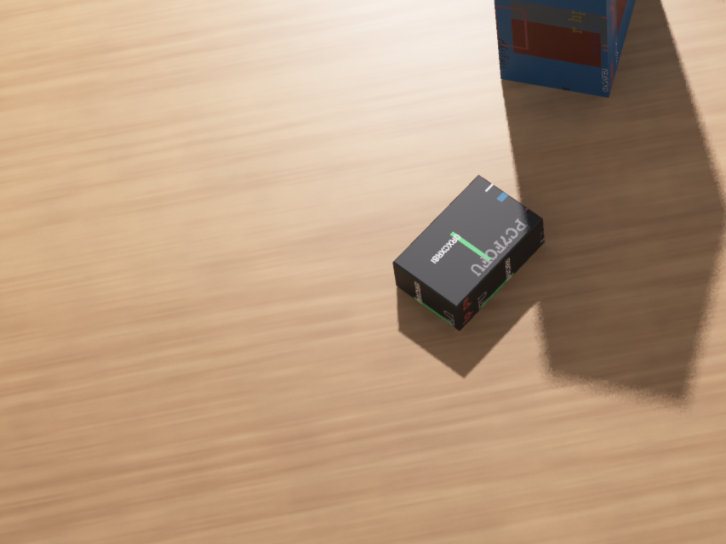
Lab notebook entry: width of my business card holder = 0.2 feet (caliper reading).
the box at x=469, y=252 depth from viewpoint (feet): 5
